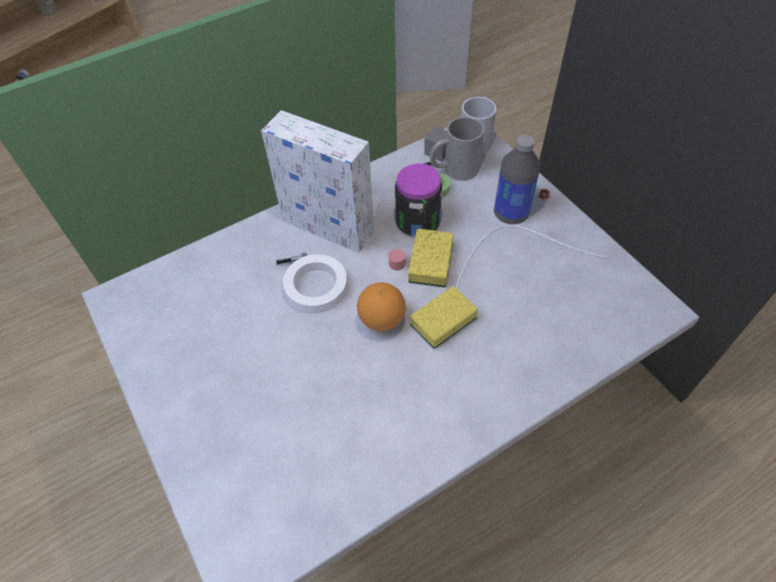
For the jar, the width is 3.2 inches.
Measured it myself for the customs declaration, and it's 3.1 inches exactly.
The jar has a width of 3.1 inches.
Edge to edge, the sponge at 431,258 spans 2.5 inches.
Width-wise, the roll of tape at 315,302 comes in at 4.2 inches.
